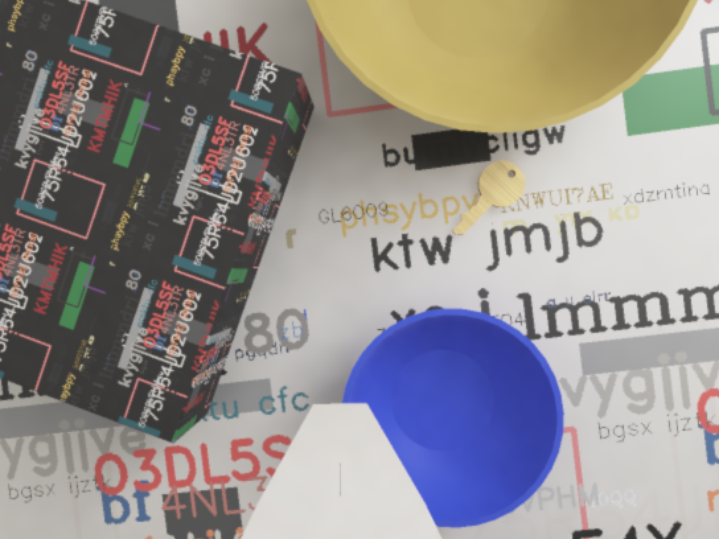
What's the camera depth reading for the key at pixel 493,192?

0.266 meters

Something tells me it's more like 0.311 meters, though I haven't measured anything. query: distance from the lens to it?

0.266 meters

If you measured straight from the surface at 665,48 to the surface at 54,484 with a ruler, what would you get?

0.36 meters

